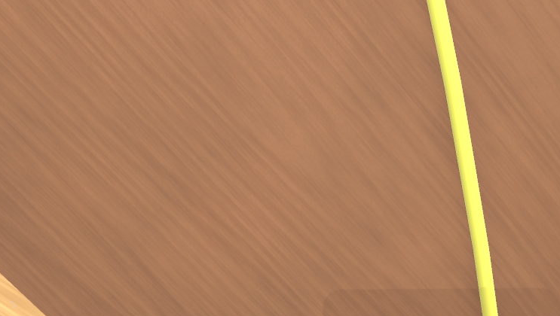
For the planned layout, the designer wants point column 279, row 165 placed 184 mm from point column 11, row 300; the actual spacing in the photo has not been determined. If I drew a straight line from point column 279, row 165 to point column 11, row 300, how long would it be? about 125 mm
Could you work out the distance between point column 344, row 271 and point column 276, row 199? about 38 mm
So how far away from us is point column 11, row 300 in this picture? about 168 mm
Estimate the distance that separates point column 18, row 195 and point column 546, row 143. about 193 mm
